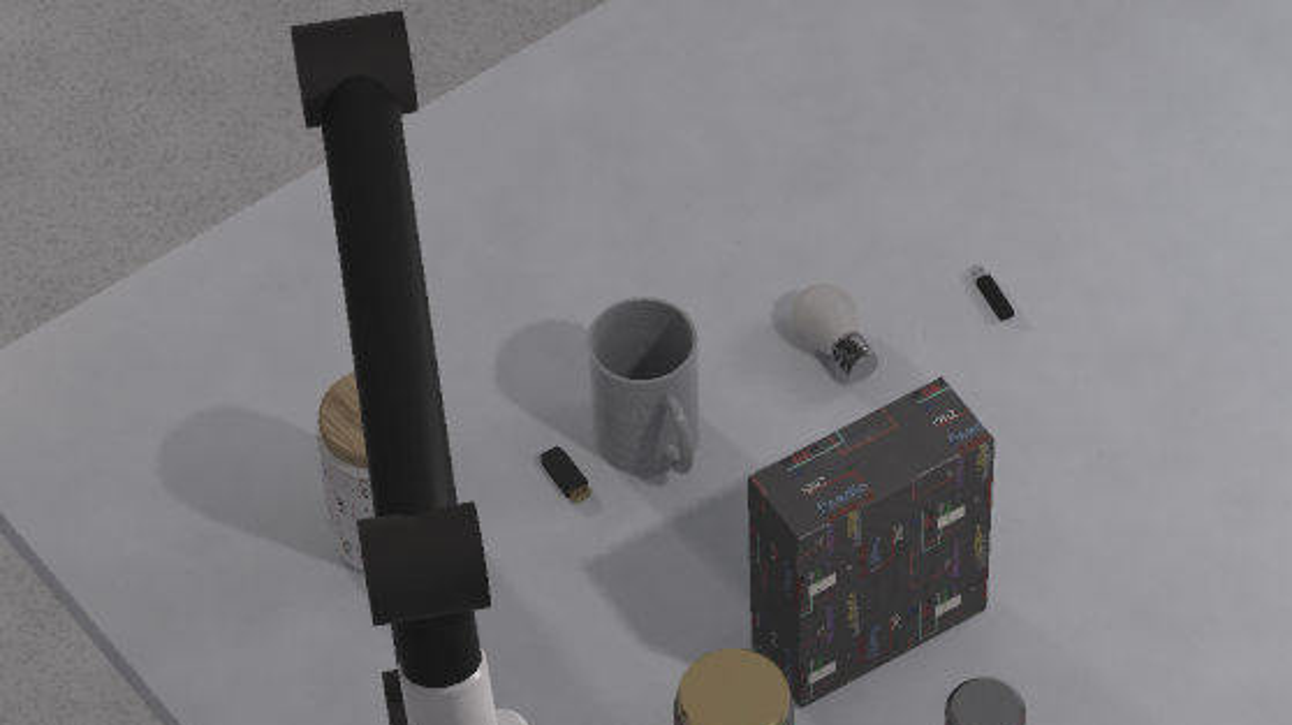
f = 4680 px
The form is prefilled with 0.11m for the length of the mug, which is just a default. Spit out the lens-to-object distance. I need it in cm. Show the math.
True span ≈ 12.7 cm
Opposite edges: (641, 297), (647, 473)
Span in pixels = √((647 - 641)² + (473 - 297)²) = 176 px
Distance from the camera = focal length × true span / span in pixels = 4680 × 12.7 / 176 = 337.7 cm
